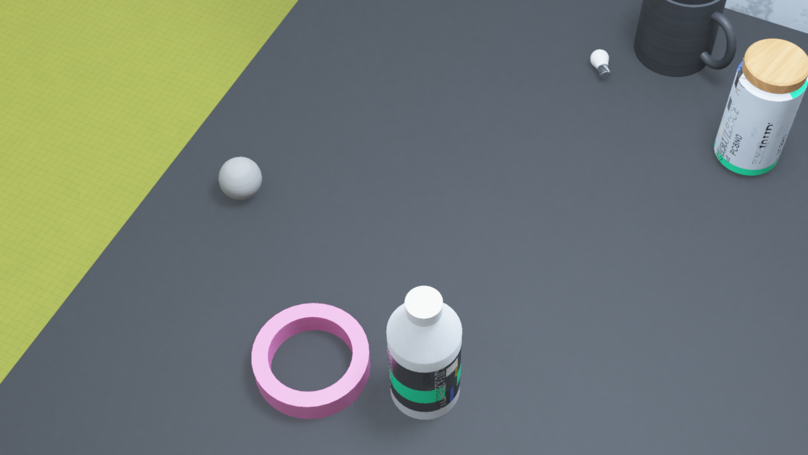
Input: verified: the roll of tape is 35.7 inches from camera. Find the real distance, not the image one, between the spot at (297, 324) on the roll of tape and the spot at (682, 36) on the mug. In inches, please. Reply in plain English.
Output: Going straight from the spot at (297, 324) on the roll of tape to the spot at (682, 36) on the mug covers 16.9 inches.
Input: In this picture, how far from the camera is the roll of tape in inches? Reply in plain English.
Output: The roll of tape sits 35.7 inches from the camera.
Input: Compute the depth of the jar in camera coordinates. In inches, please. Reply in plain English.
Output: Along the camera's viewing axis, the jar is 36.3 inches out.
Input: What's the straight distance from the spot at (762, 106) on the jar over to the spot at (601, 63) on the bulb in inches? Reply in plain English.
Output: The segment joining the spot at (762, 106) on the jar and the spot at (601, 63) on the bulb has a length of 7.2 inches.
